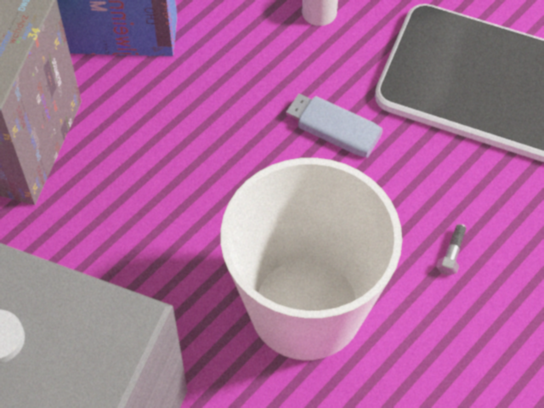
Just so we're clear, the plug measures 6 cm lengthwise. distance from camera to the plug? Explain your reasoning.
Physical span = 6.0 cm (from the question)
Endpoints: (292, 104), (375, 143)
Apparent span = √((375 − 292)² + (143 − 104)²) = 92 px
Focal length ≈ 1150 px
Distance from the camera = focal length × physical span / apparent span = 1150 × 6.0 / 92 = 75.0 cm
